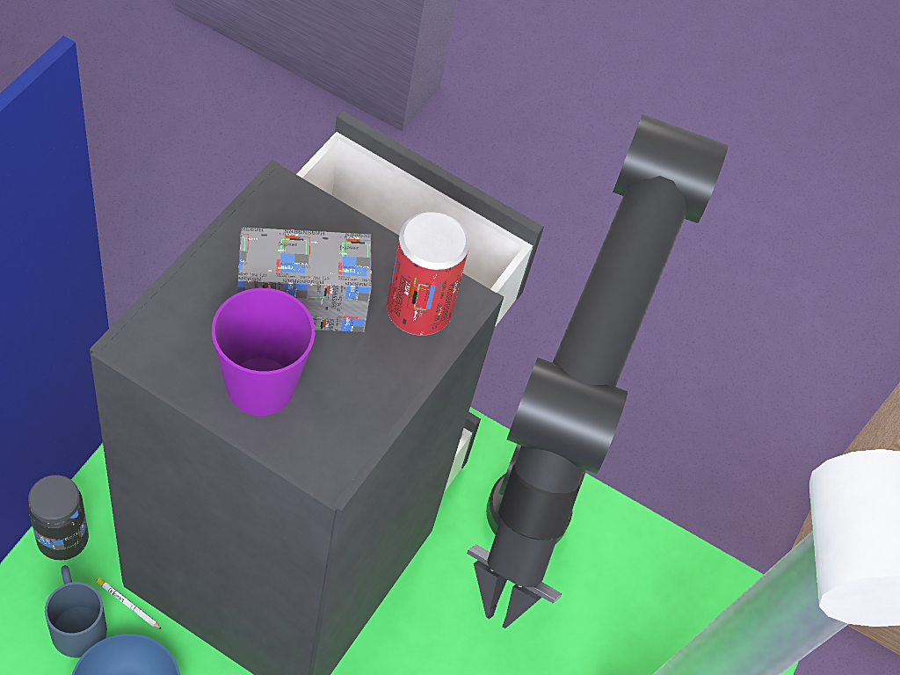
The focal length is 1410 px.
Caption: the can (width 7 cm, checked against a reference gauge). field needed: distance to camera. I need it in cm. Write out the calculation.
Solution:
Real size ≈ 7.0 cm (from the question)
Endpoints: (394, 265), (459, 282)
Size in pixels = √((459 - 394)² + (282 - 265)²) = 67 px
Depth = focal length × real size / size in pixels = 1410 × 7.0 / 67 = 147.3 cm
